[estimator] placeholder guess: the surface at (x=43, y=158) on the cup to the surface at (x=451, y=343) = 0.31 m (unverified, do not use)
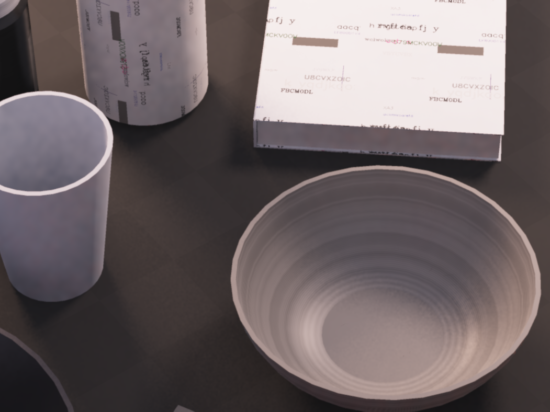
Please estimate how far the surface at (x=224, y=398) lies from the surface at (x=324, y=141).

0.21 m.

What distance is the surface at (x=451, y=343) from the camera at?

1.23 m.

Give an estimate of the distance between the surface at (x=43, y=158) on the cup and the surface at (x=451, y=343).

0.27 m.

